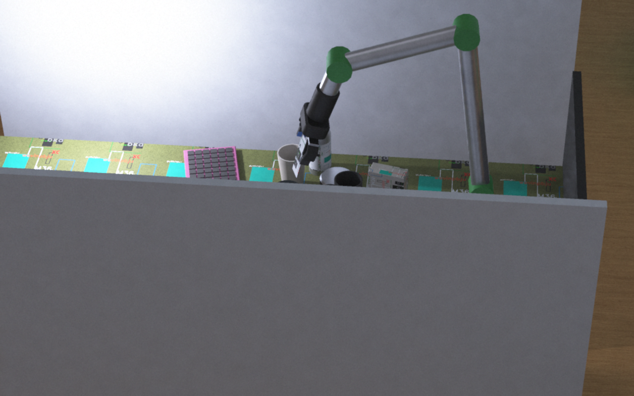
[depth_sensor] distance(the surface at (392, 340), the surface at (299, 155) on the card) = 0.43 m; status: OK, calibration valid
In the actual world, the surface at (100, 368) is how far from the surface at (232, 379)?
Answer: 0.23 m
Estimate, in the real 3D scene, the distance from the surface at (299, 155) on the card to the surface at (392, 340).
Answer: 0.43 m
